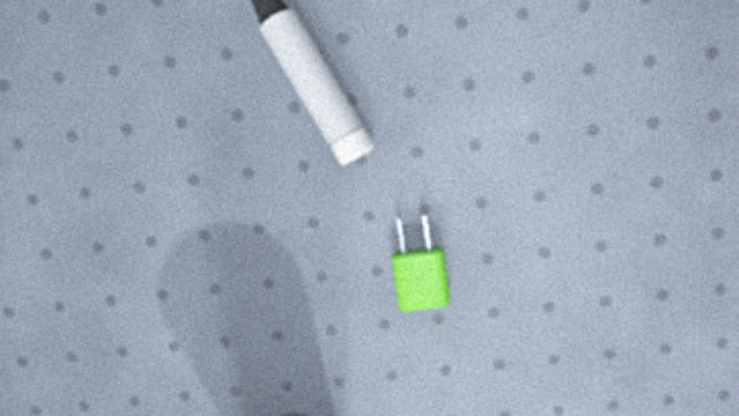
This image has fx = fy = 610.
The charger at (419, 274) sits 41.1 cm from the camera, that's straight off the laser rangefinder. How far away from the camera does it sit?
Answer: 41.1 cm
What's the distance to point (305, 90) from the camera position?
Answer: About 40.9 cm
